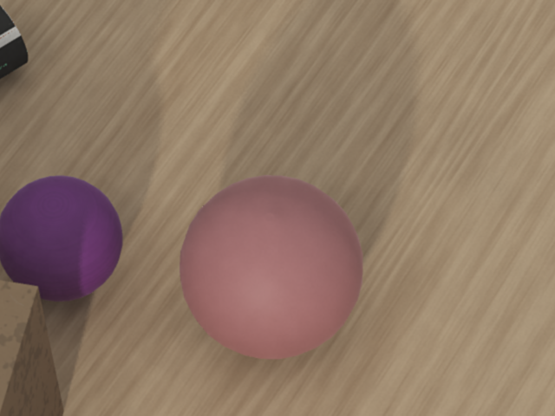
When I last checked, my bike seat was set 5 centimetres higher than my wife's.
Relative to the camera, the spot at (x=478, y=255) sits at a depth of 71 centimetres.
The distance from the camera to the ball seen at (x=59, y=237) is 68 centimetres.
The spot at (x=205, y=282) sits 66 centimetres from the camera.
